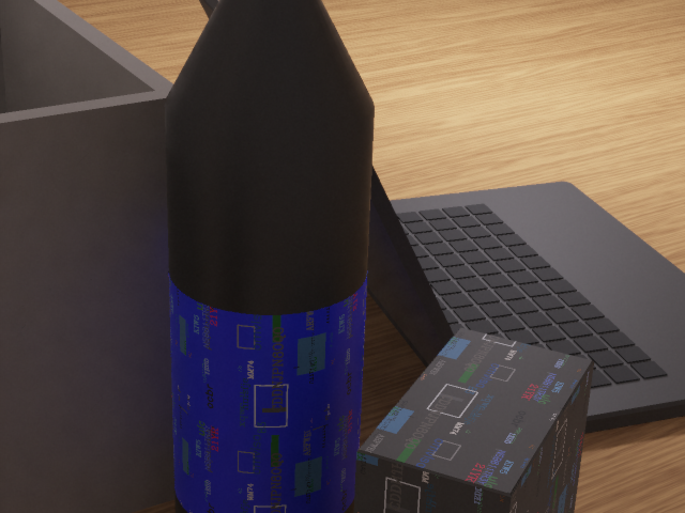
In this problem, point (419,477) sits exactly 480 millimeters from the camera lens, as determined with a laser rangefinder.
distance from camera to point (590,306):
884 millimeters
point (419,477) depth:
480 millimeters
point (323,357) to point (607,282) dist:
390 millimeters
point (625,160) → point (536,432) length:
693 millimeters
